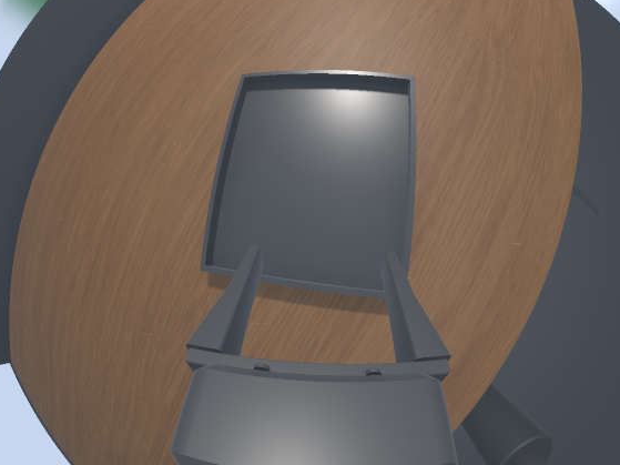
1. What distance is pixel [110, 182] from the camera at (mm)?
The camera is 309 millimeters from pixel [110, 182].
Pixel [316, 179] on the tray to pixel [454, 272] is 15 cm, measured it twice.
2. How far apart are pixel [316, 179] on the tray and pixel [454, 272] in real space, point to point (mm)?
I'll go with the given 150 millimeters.
